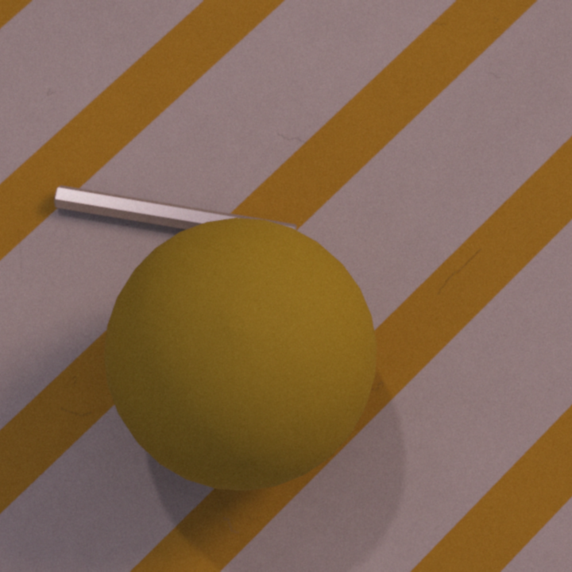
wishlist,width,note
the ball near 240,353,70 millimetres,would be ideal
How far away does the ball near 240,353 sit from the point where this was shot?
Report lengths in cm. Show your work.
Physical size ≈ 4.4 cm
Opposite edges: (142, 262), (338, 446)
Apparent size = √((338 - 142)² + (446 - 262)²) = 269 px
Focal length ≈ 1410 px
Distance from the camera = focal length × physical size / apparent size = 1410 × 4.4 / 269 = 23.1 cm
